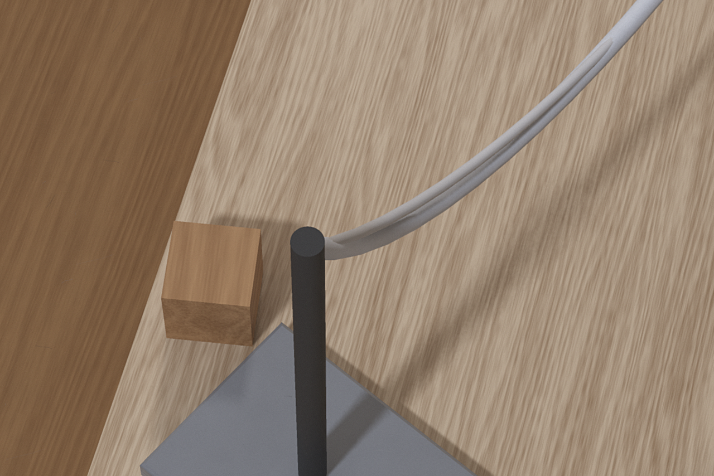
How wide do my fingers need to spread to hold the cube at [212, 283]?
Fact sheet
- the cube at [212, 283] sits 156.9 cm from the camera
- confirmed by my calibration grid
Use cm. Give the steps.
Distance ~ 156.9 cm (your figure)
Edge pixels: (164, 278), (260, 288)
Size in pixels = sqrt((260 - 164)**2 + (288 - 278)**2) = 97 px
Focal length ~ 2430 px
Physical size = distance * size in pixels / focal length = 156.9 * 97 / 2430 = 6.3 cm
